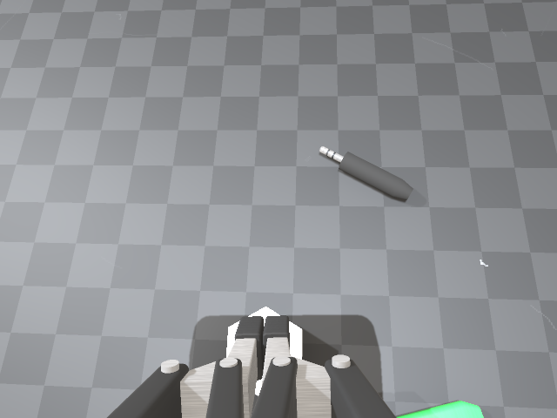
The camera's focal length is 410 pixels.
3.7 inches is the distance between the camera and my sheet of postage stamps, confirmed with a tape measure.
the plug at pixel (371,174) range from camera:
8 inches.
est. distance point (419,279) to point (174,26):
8 inches.
